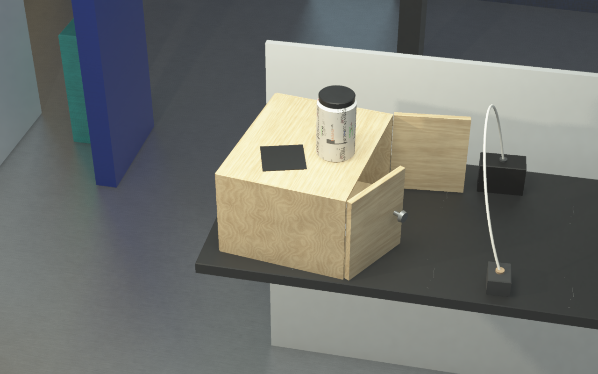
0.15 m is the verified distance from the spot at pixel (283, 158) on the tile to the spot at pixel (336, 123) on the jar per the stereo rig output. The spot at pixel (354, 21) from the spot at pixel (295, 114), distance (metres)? 2.96 m
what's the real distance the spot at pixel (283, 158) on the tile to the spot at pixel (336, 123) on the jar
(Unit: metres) 0.15 m
